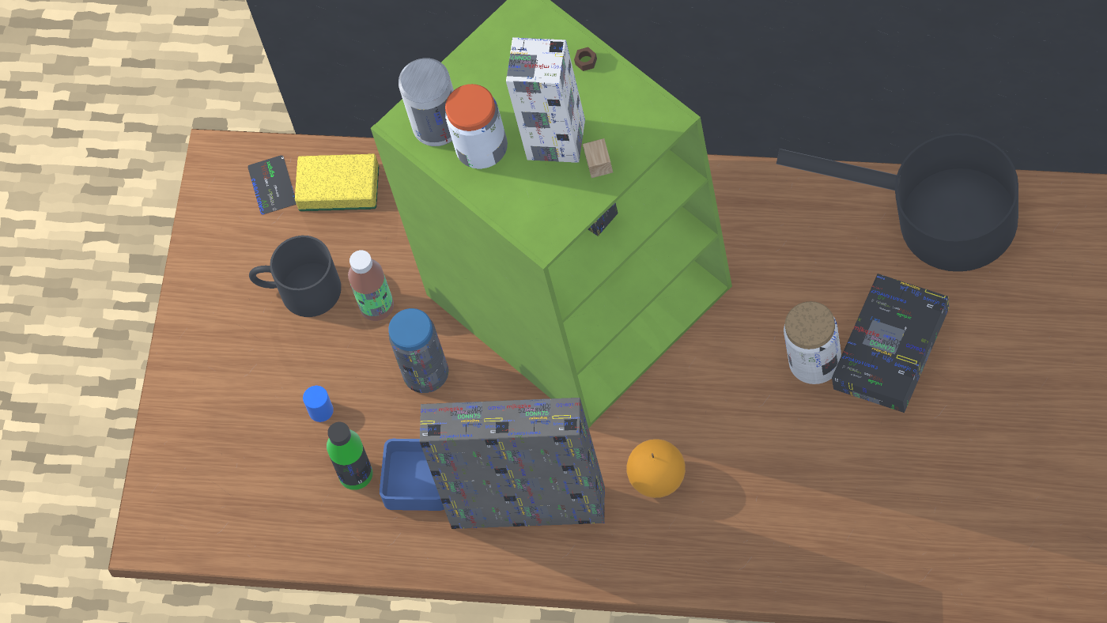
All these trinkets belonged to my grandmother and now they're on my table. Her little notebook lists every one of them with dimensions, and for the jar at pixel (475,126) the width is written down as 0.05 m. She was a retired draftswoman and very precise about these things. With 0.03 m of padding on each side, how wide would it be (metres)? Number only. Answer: 0.11
